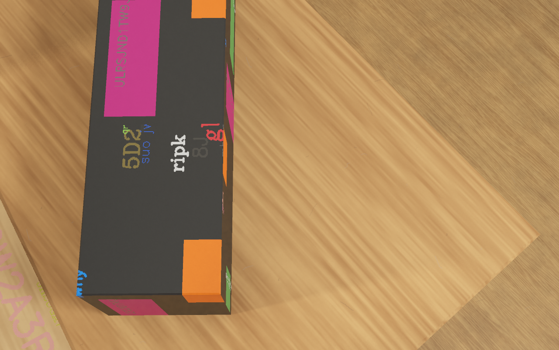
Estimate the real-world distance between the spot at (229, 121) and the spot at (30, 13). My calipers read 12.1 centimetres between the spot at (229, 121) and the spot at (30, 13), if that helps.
12.1 centimetres.
